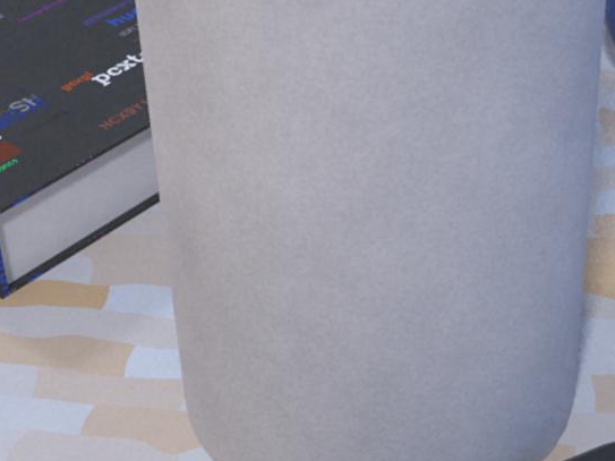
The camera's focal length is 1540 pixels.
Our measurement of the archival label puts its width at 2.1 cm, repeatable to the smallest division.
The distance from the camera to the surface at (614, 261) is 32.1 cm.
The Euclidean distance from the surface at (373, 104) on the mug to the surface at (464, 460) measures 7.4 cm.
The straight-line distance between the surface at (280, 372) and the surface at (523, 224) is 4.6 cm.
